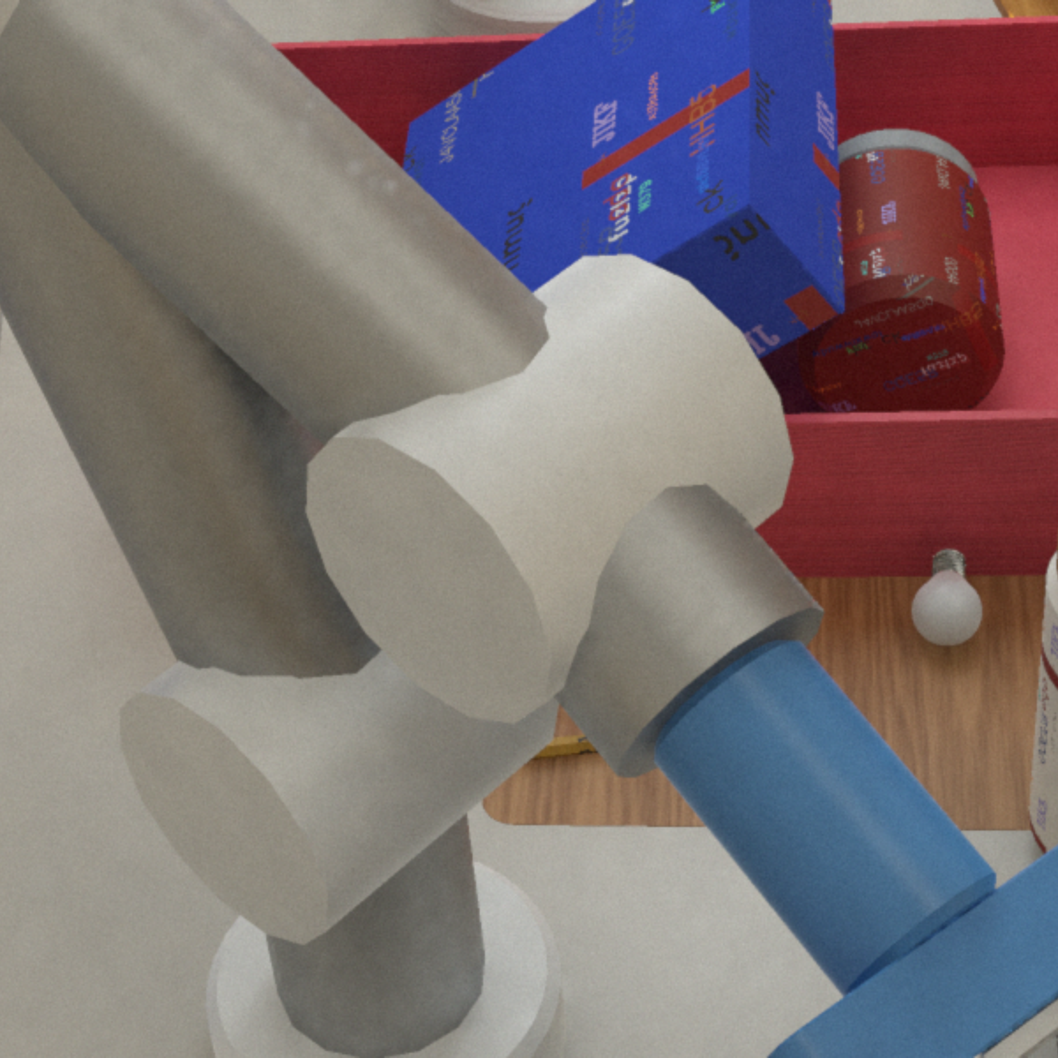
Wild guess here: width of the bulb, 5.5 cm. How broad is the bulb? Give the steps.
Depth ≈ 96.8 cm
Edge pixels: (922, 586), (981, 614)
Apparent span = √((981 − 922)² + (614 − 586)²) = 65 px
Focal length ≈ 2740 px
True span = depth × apparent span / focal length = 96.8 × 65 / 2740 = 2.3 cm
